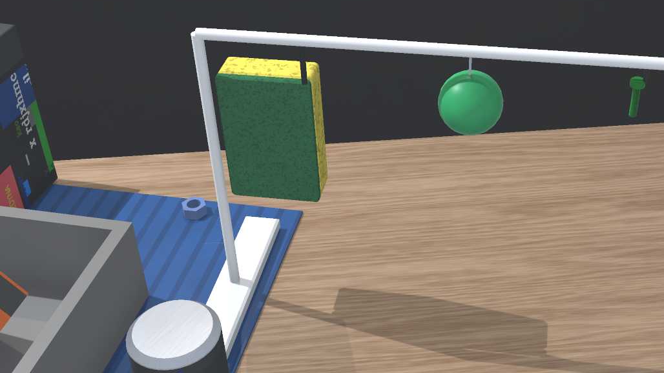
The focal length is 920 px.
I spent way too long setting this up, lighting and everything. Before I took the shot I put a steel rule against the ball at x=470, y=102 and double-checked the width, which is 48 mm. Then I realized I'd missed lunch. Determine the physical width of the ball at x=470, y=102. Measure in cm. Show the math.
Actual size ≈ 4.8 cm (your figure)
No estimate is needed, so the answer is 4.8 cm.
